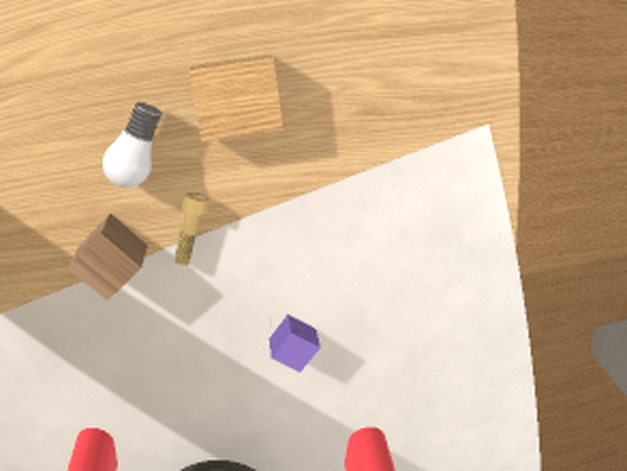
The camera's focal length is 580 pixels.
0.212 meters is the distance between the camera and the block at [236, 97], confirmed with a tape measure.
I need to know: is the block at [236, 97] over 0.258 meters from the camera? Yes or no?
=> No
